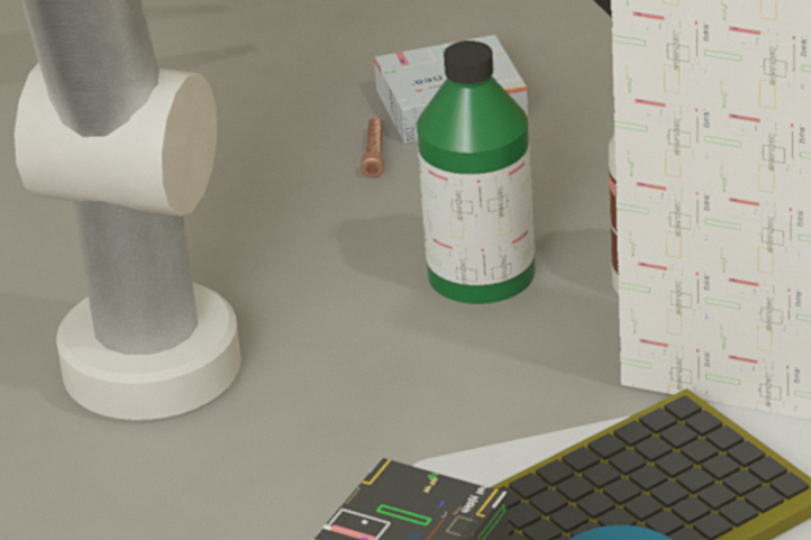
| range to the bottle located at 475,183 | 1.76 m |
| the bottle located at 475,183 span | 0.17 m |
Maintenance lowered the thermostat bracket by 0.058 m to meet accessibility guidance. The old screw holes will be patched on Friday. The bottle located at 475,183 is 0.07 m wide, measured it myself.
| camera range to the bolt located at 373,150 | 2.03 m |
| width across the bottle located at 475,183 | 0.07 m |
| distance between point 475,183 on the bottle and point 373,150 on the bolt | 0.21 m |
